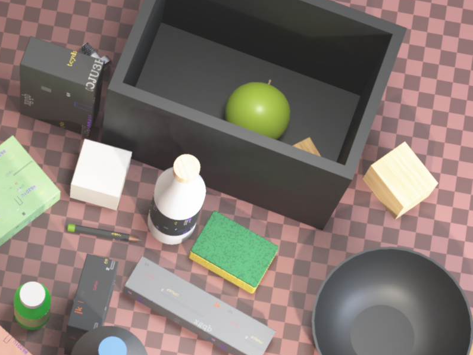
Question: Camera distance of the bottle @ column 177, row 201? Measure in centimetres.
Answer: 215 centimeters

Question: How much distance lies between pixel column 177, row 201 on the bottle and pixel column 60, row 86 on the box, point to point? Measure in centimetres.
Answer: 20 centimeters

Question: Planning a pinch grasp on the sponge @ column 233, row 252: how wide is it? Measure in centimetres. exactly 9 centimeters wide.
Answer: 9 centimeters

